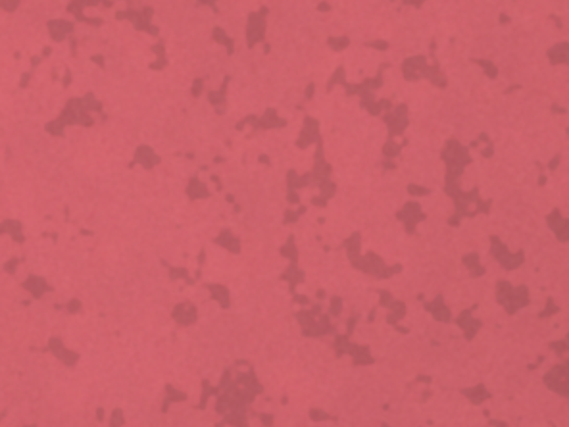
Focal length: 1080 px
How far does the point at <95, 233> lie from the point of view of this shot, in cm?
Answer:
23.1
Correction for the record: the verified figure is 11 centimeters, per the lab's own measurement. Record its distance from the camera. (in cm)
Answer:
11
